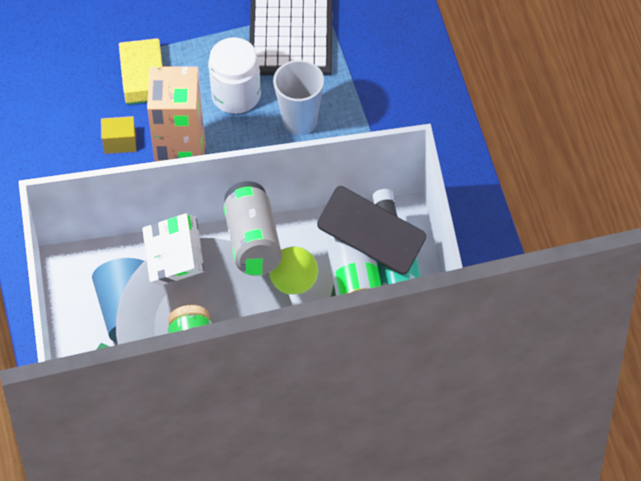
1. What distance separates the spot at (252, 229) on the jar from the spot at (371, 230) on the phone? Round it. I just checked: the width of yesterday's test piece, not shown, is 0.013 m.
Around 0.2 m, point to point.
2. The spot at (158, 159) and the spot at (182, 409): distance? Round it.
It's about 0.7 m.
